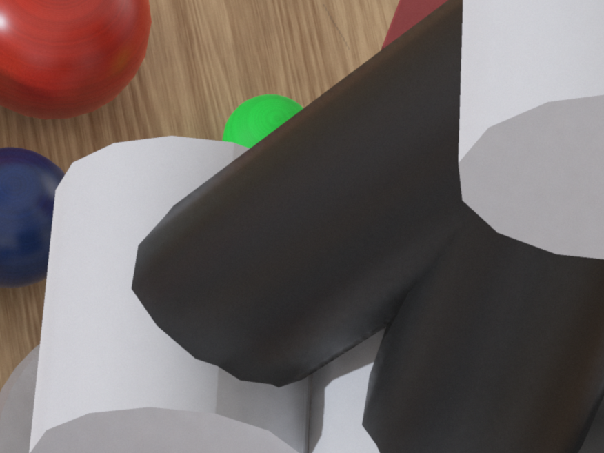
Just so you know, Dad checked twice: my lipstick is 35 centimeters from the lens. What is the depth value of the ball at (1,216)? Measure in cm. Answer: About 122 centimeters.
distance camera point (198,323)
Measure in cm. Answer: About 104 centimeters.
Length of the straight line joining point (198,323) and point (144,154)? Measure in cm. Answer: About 8 centimeters.
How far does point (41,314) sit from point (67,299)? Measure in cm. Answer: About 18 centimeters.
